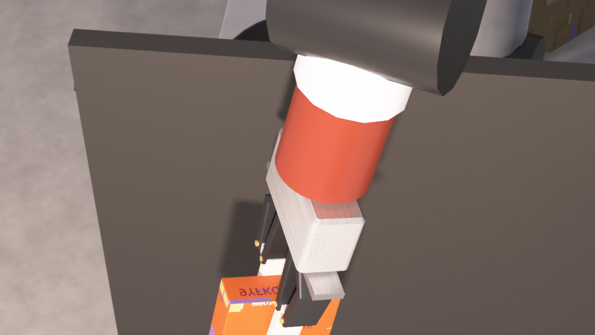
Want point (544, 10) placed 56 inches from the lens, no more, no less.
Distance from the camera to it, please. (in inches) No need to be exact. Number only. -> 62
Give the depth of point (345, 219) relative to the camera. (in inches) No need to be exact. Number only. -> 33
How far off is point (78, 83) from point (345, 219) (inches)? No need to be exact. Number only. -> 11
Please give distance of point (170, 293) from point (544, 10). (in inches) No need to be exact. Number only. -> 25
